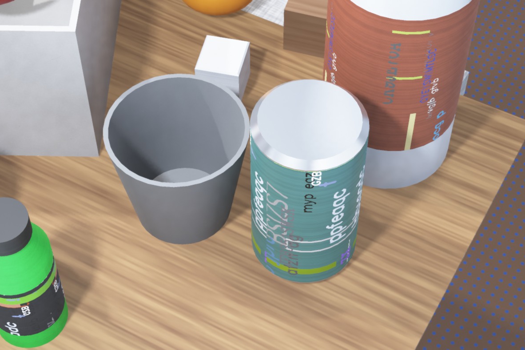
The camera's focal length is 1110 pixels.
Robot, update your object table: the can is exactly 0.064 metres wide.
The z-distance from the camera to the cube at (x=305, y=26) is 0.783 metres.
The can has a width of 0.064 metres.
